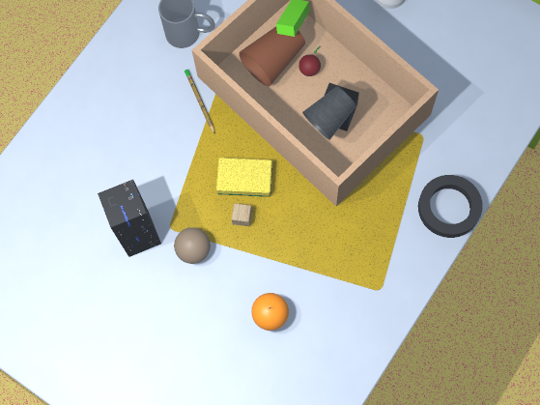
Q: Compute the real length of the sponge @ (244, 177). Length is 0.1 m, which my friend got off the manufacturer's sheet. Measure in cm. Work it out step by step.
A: Real size ~ 10.0 cm (given)
So the length is 10.0 cm.
